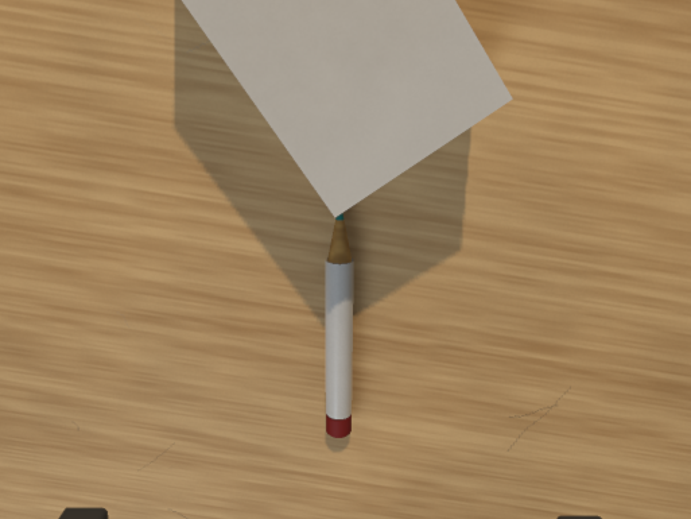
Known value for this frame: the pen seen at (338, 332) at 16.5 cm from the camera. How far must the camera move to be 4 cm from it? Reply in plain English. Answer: It works out to 12.5 cm.
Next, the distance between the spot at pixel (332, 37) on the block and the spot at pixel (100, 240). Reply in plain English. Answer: I get 10 cm.
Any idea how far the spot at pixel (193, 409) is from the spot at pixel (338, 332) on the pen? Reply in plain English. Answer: Straight line: 6.2 cm.
